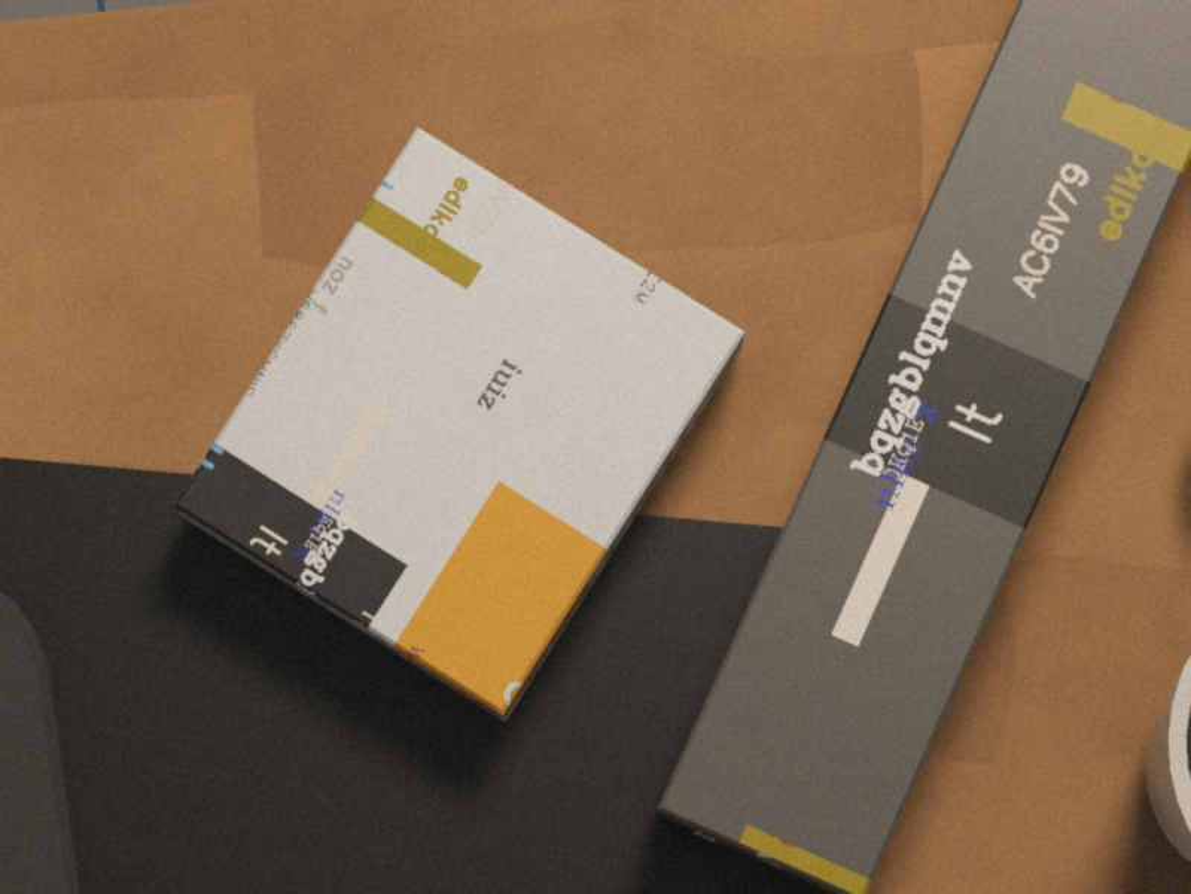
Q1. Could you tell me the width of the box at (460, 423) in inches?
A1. 3

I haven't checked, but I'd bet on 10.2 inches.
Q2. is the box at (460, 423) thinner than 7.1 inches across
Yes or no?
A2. Yes.

